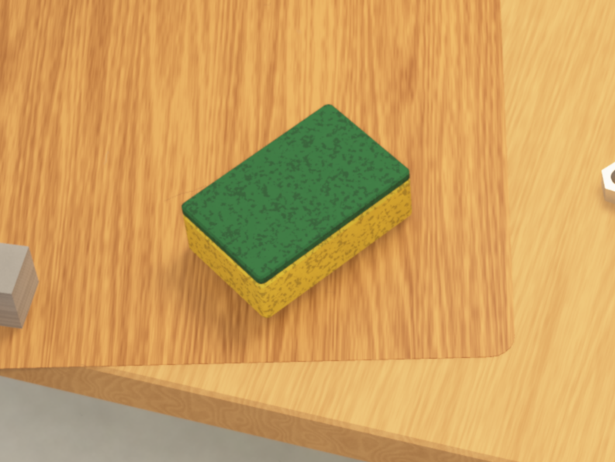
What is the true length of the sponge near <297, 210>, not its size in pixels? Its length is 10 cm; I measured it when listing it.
10 cm.
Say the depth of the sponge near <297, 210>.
102.7 cm.
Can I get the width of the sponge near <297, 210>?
6.8 cm.
